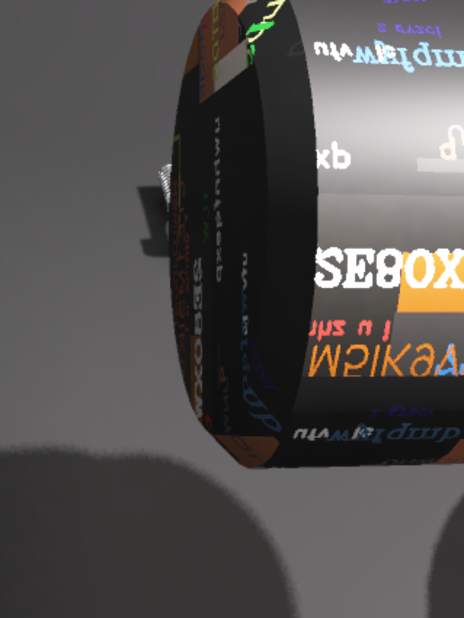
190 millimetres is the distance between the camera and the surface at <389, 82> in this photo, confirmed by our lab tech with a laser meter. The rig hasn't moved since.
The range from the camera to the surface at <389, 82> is 190 millimetres.
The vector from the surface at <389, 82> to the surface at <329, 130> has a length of 10 millimetres.
